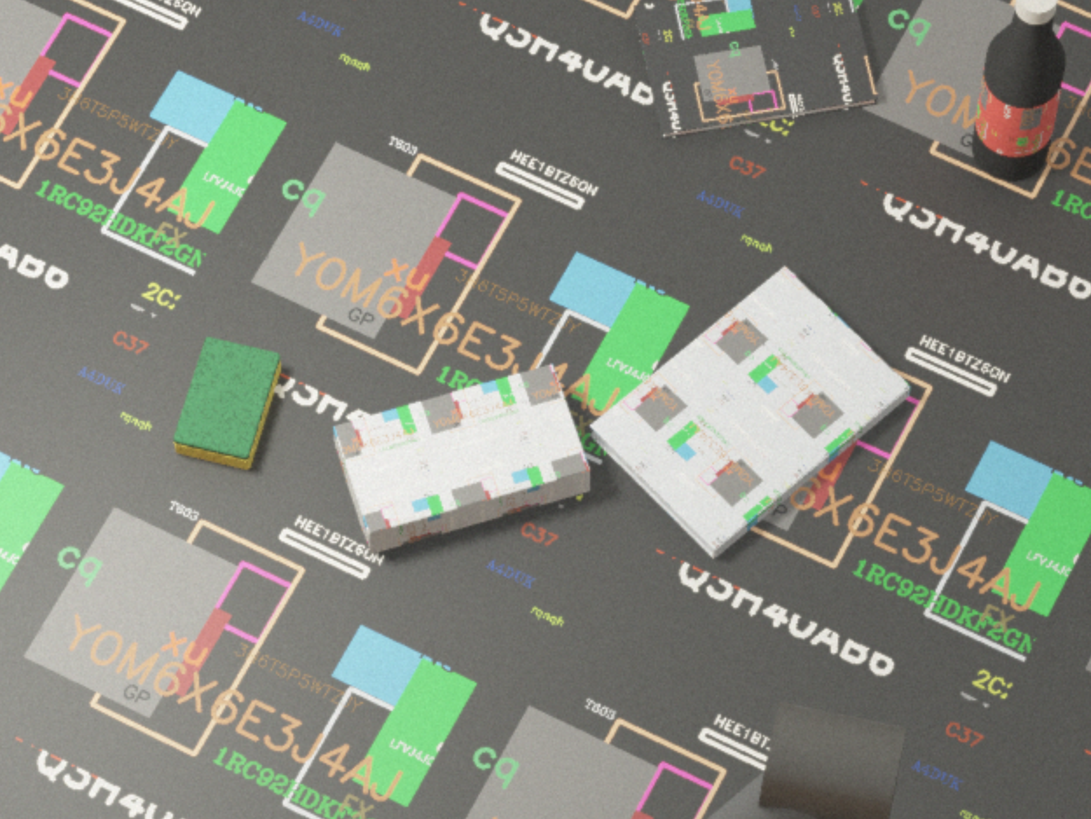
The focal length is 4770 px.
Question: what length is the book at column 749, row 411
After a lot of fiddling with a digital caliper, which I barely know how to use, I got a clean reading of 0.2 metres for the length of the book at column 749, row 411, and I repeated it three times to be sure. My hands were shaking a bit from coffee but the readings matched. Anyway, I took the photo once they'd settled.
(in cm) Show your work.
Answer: Physical span = 20.0 cm (given)
So the length is 20.0 cm.
